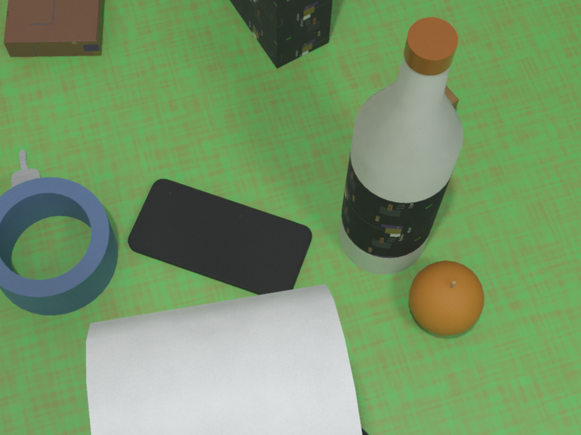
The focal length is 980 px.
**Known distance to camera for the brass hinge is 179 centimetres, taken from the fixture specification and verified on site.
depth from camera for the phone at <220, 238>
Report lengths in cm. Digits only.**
83.4

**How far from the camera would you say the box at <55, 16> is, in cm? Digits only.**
90.1

